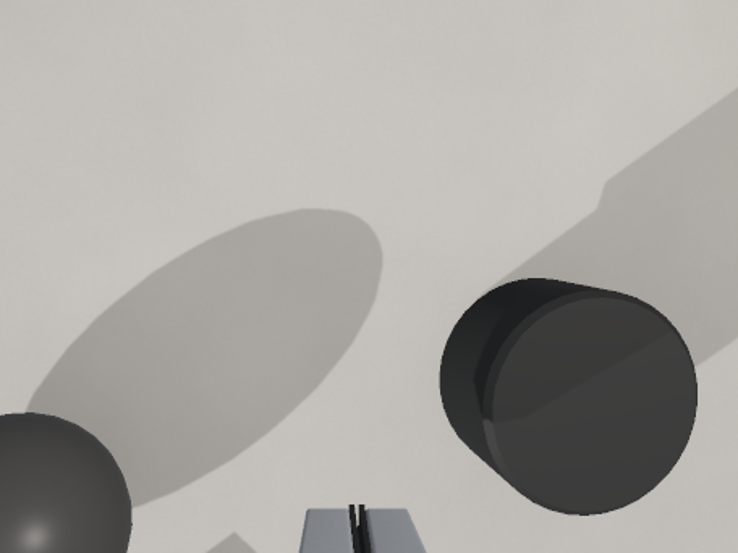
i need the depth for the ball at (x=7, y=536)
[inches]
around 4.2 inches
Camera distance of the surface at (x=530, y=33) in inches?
around 6.4 inches
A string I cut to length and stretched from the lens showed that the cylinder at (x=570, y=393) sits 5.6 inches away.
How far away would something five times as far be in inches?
28 inches
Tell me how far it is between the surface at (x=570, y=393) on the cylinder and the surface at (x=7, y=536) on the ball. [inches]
around 4.2 inches
